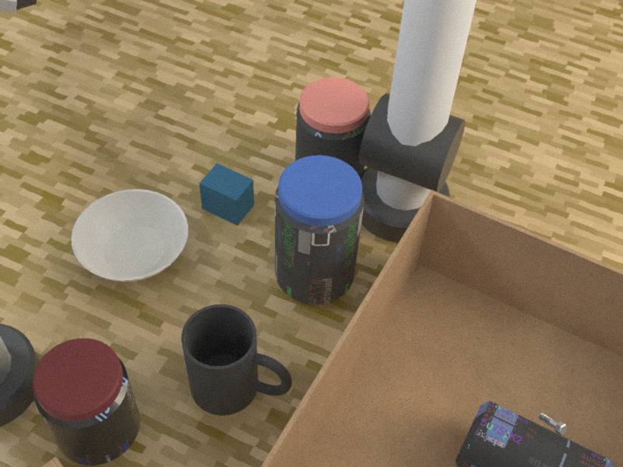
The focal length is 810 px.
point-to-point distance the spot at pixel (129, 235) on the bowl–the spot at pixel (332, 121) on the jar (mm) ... 257
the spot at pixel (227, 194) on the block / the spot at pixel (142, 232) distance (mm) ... 104
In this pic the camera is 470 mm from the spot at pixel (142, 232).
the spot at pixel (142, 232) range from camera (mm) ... 470
